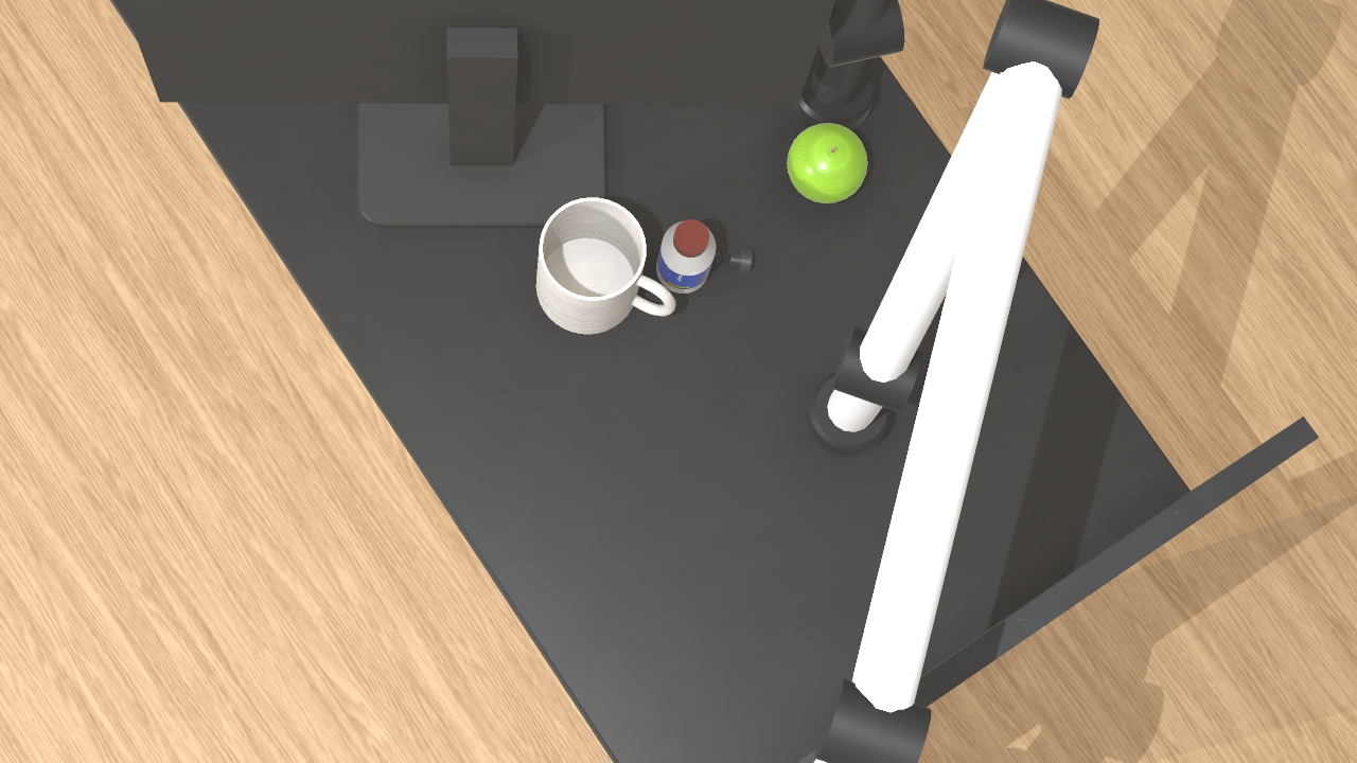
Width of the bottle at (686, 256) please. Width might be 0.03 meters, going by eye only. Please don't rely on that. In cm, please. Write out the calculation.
Depth ≈ 212.3 cm
Edge pixels: (661, 248), (710, 264)
Size in pixels = √((710 - 661)² + (264 - 248)²) = 52 px
Focal length ≈ 2490 px
True size = depth · size in pixels / focal length = 212.3 · 52 / 2490 = 4.4 cm
